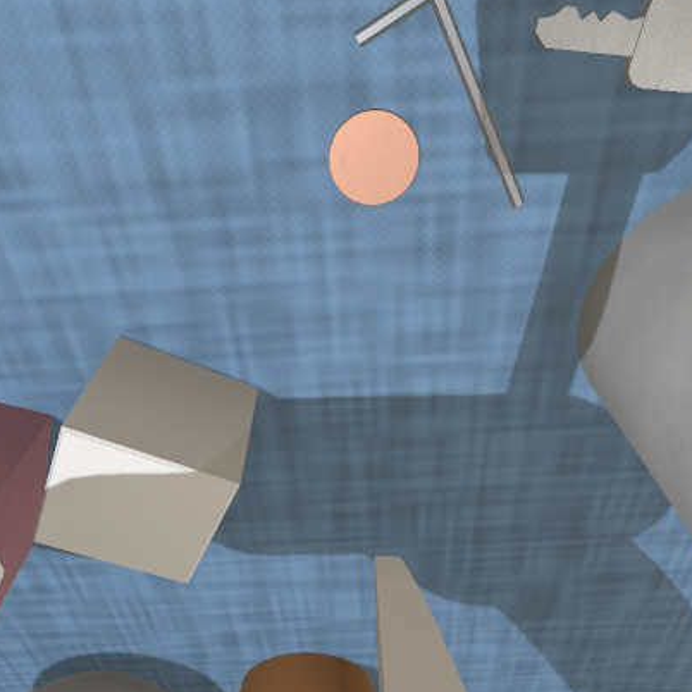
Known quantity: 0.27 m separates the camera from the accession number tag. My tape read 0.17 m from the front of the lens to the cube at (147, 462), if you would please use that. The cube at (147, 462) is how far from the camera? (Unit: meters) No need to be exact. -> 0.17 m.
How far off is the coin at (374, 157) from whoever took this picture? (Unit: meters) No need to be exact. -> ~0.18 m.
